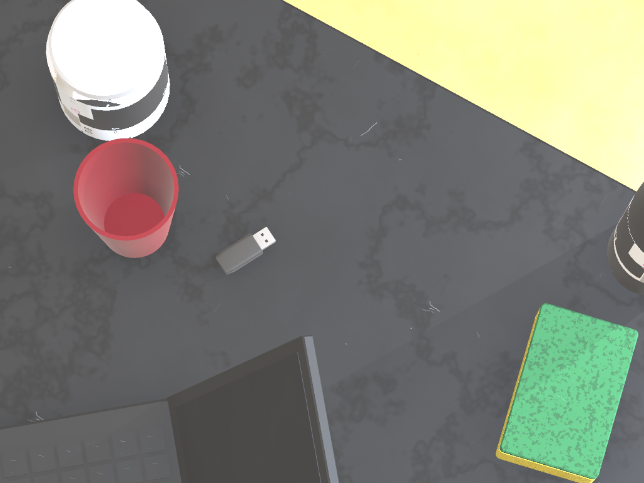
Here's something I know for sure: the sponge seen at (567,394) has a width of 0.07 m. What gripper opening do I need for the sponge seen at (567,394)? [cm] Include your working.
Actual size = 7.0 cm, as given
No estimate is needed, so the answer is 7.0 cm.
